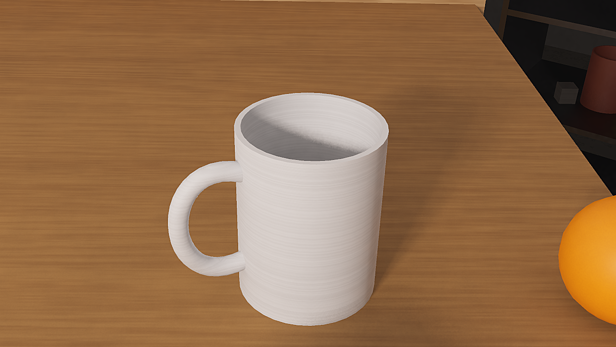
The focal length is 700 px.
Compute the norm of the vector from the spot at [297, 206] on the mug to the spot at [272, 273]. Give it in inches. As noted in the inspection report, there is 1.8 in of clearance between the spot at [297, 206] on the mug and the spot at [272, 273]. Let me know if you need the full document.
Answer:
1.8 in
